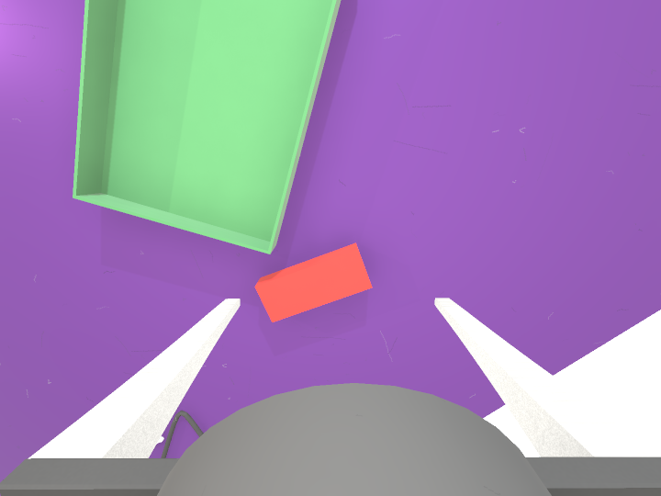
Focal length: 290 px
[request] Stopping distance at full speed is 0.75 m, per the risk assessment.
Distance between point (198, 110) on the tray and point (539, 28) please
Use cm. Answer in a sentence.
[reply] The direct distance between point (198, 110) on the tray and point (539, 28) works out to 25.1 cm.
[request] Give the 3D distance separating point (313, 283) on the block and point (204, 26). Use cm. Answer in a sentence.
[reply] A string stretched from point (313, 283) on the block to point (204, 26) would measure 19.9 cm.
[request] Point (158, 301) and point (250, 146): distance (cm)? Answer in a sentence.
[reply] The direct distance between point (158, 301) and point (250, 146) works out to 16.1 cm.
